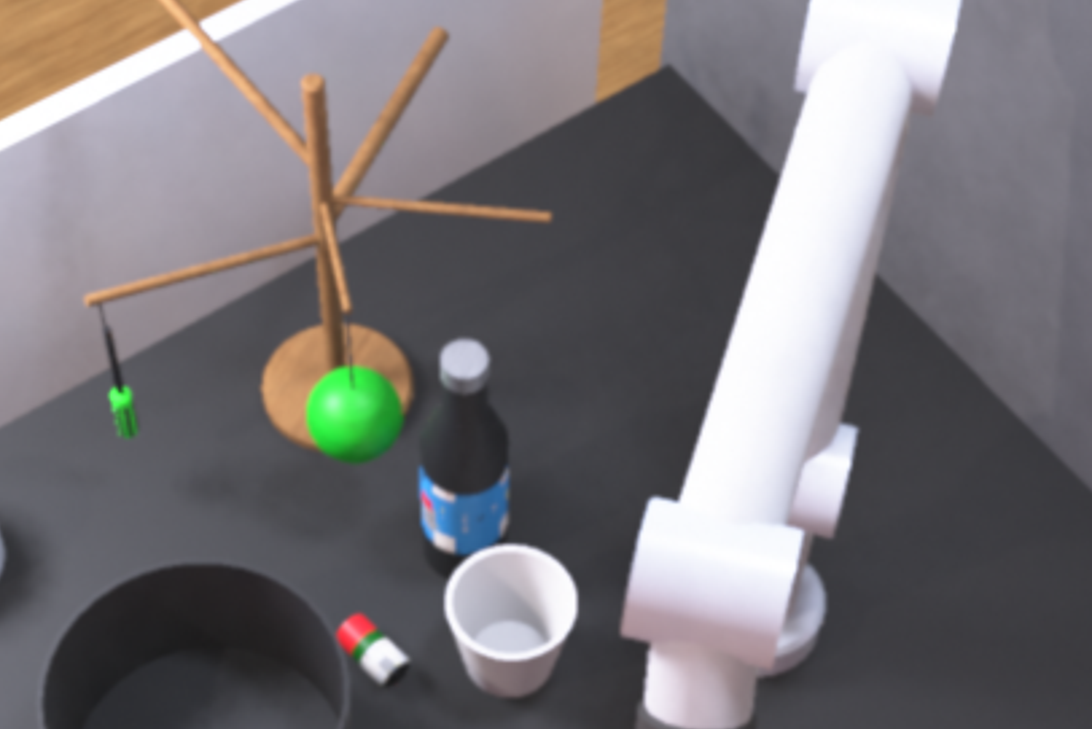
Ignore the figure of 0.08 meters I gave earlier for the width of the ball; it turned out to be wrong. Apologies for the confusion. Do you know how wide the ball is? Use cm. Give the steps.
Distance ≈ 161.3 cm
Opposite edges: (307, 414), (402, 414)
Apparent size = 402 - 307 = 95 px
Focal length ≈ 2380 px
Actual size = distance · apparent size / focal length = 161.3 · 95 / 2380 = 6.4 cm
